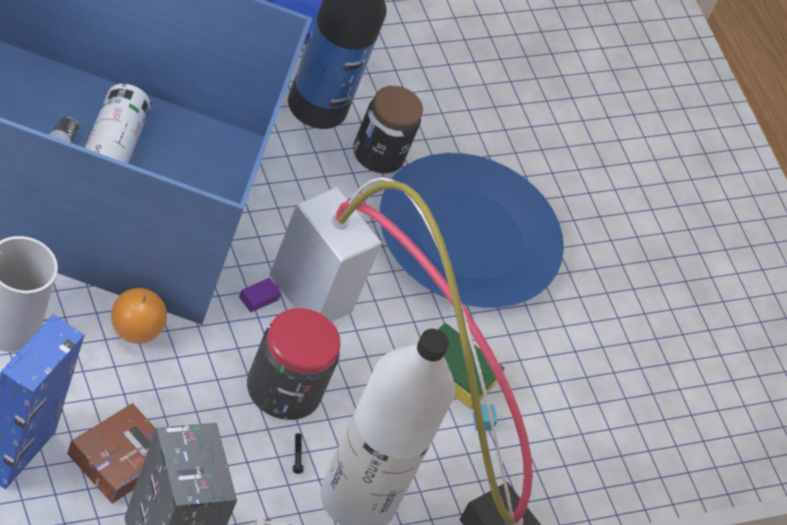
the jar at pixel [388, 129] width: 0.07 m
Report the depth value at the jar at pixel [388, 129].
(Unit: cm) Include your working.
Actual size ~ 7.0 cm (given)
Opposite edges: (363, 118), (413, 140)
Size in the image = sqrt((413 - 363)**2 + (140 - 118)**2) = 55 px
Focal length ~ 2660 px
Depth = focal length * actual size / size in the image = 2660 * 7.0 / 55 = 338.5 cm
